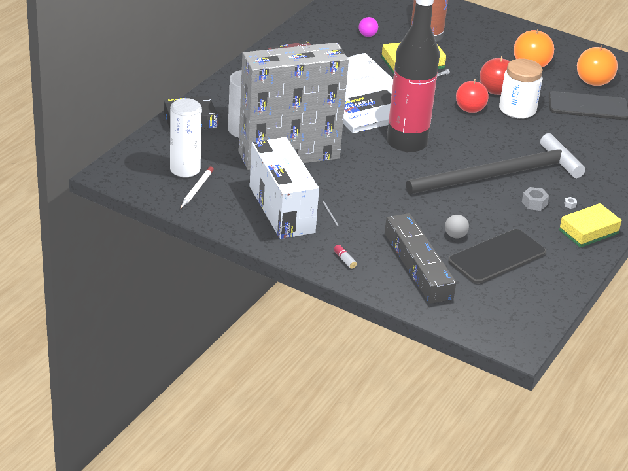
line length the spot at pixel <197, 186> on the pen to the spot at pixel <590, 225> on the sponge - 0.67 meters
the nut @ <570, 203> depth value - 2.49 meters
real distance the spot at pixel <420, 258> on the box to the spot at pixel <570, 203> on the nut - 0.35 meters
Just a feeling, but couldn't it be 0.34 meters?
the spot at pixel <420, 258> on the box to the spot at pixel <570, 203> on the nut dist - 0.35 meters
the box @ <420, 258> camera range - 2.29 meters
